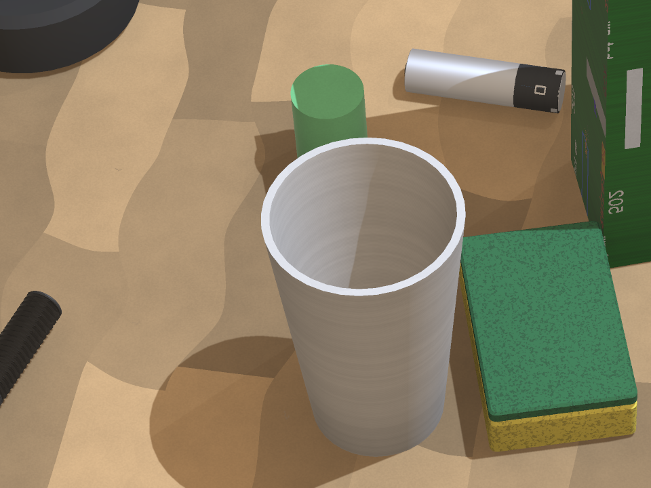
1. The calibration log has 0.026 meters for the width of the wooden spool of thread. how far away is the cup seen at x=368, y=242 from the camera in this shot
about 1.077 meters
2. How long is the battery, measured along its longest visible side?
about 0.067 meters
